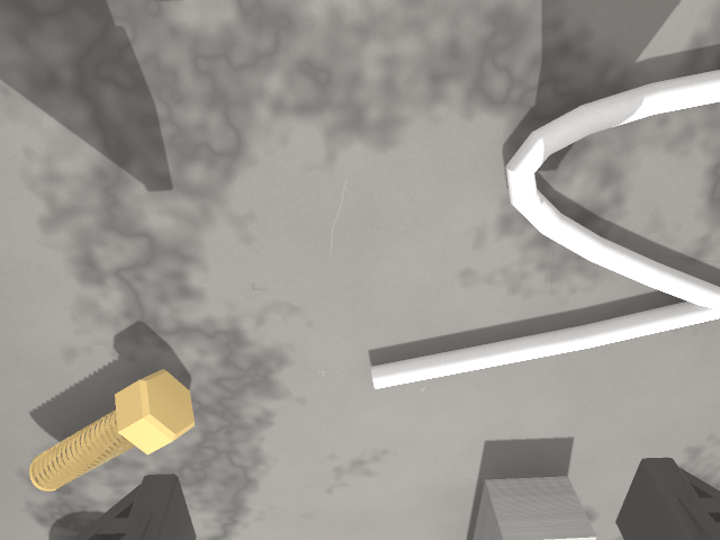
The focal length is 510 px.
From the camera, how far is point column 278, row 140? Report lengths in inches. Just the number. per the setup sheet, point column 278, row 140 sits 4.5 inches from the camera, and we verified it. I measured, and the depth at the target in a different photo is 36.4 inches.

4.5

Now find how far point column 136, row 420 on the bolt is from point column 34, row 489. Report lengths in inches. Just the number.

2.9

